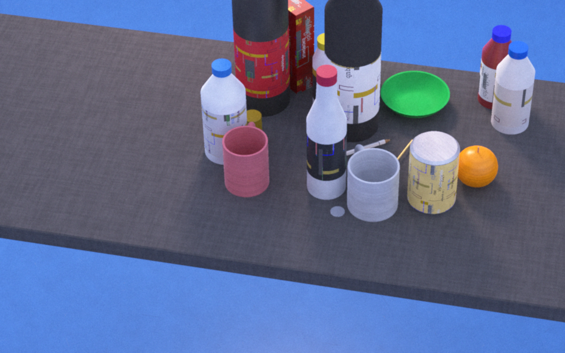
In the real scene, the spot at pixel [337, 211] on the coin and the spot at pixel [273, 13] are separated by 0.32 meters, point to point.
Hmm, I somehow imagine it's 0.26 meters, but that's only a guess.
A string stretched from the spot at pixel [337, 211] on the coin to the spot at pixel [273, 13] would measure 0.32 meters.
